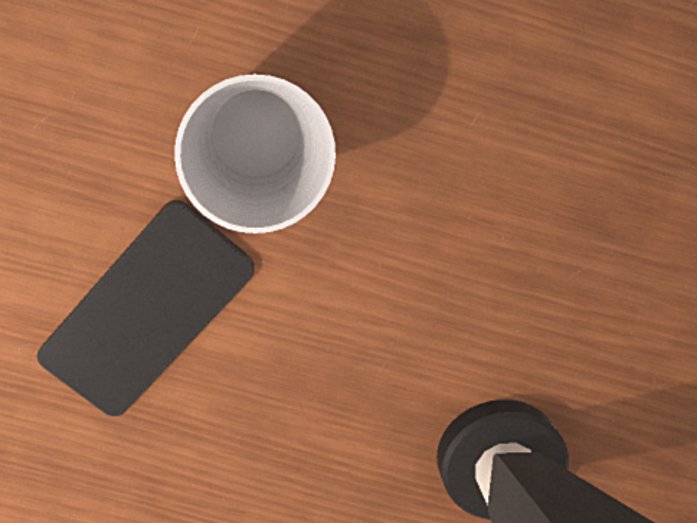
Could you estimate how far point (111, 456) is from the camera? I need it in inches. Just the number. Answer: 21.1
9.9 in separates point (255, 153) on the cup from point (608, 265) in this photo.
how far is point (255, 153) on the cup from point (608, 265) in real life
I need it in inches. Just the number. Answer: 9.9
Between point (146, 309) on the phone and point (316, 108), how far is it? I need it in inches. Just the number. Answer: 7.6
